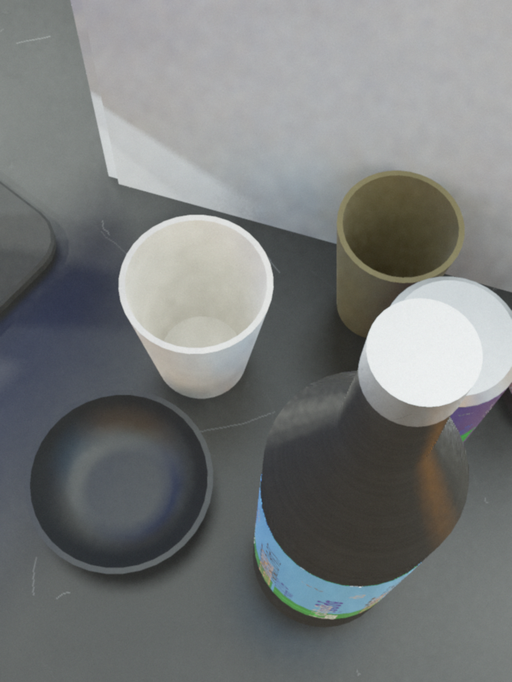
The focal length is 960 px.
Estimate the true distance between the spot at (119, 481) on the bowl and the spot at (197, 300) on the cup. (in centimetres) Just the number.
11
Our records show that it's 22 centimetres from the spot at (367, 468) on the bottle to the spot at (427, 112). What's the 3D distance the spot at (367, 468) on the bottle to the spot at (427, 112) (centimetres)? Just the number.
22
